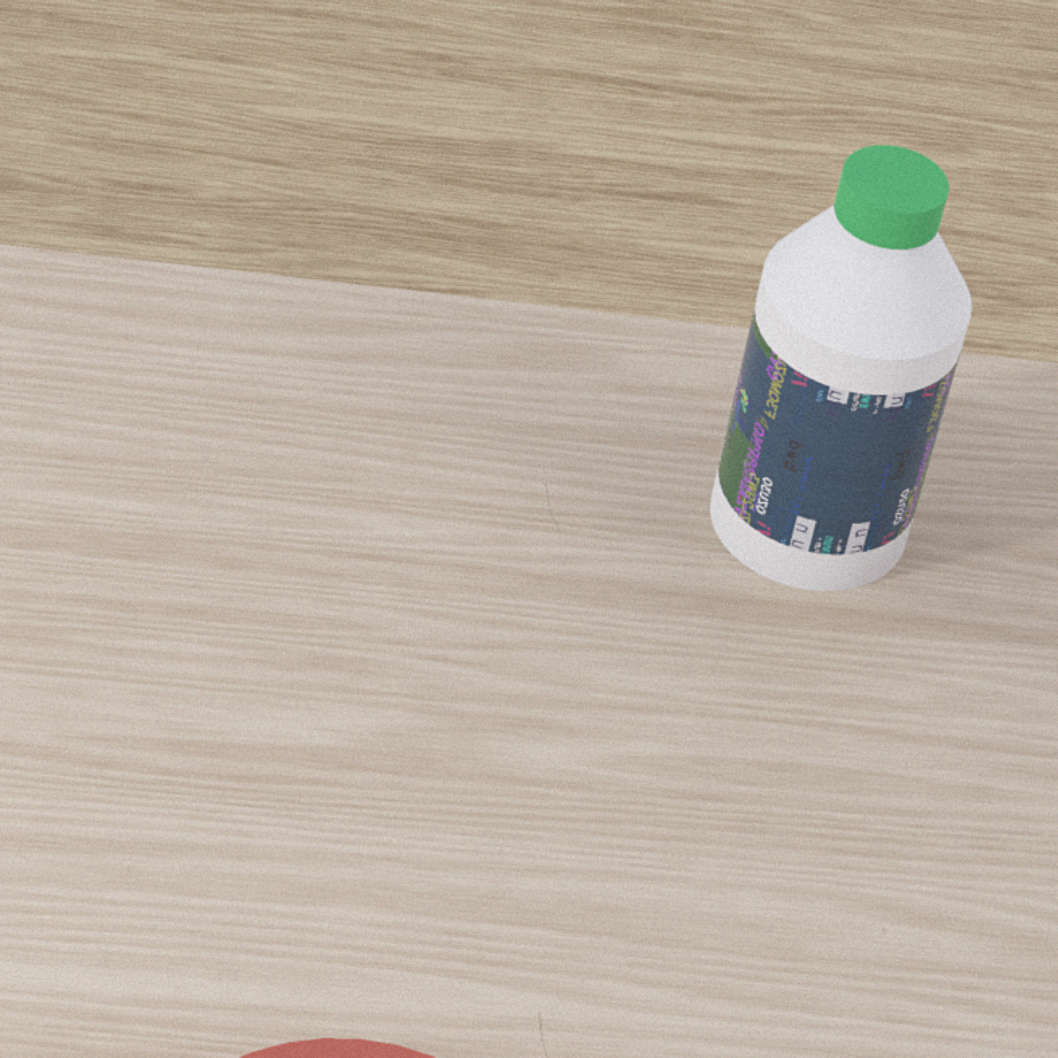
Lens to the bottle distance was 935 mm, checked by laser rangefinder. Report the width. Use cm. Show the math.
Distance ≈ 93.5 cm (your figure)
Edges: (747, 342), (948, 391)
Apparent size = √((948 − 747)² + (391 − 342)²) = 207 px
Focal length ≈ 3440 px
Real size = distance × apparent size / focal length = 93.5 × 207 / 3440 = 5.6 cm
